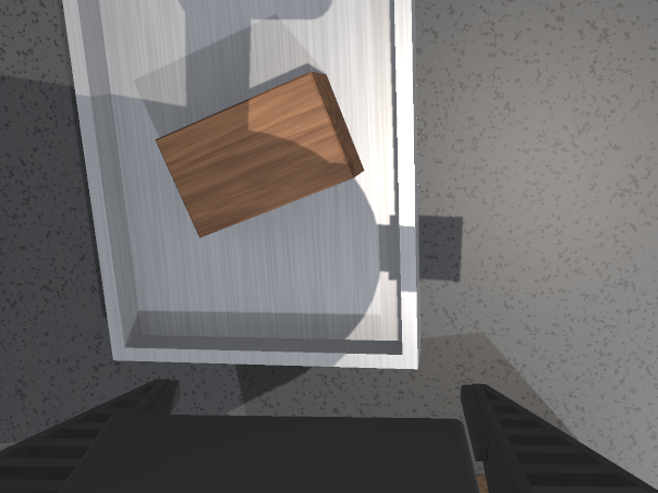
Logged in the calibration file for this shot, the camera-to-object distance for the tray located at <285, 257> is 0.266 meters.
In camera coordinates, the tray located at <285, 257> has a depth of 0.266 meters.
